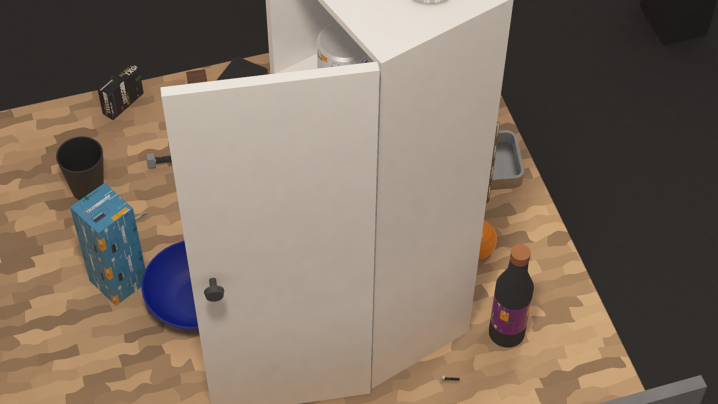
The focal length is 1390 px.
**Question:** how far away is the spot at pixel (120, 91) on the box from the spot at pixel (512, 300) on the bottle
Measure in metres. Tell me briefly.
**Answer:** Just about 0.84 m.

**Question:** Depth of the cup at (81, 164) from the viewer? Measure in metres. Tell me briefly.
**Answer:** 2.45 m or so.

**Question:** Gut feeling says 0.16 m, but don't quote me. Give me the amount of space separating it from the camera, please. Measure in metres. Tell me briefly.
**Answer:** About 2.45 m.

